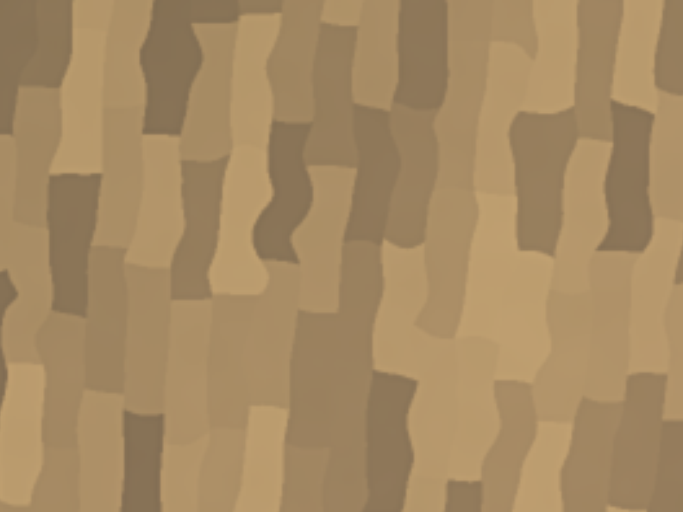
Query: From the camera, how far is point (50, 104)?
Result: Point (50, 104) is at a depth of 24.8 cm.
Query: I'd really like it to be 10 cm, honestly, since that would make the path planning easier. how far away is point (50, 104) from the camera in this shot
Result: Point (50, 104) is at a depth of 24.8 cm.
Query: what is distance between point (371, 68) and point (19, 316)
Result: Between point (371, 68) and point (19, 316), the distance is 9.5 cm.
